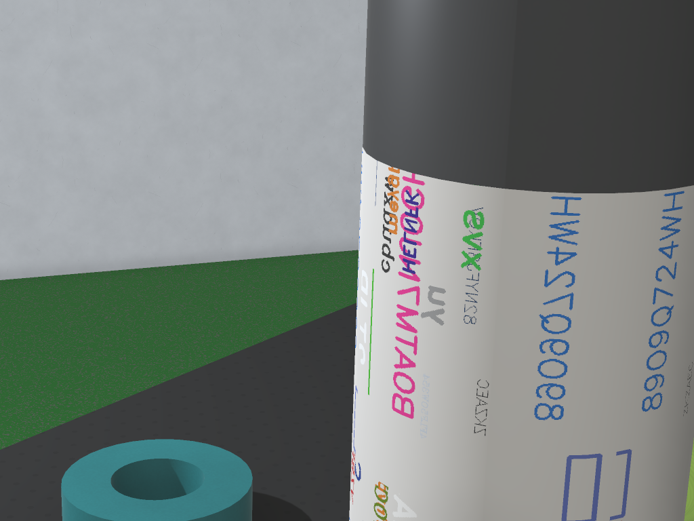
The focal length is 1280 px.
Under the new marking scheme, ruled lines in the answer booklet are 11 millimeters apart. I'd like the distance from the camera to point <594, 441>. approximately 292 millimeters
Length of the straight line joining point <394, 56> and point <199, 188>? approximately 2702 millimeters
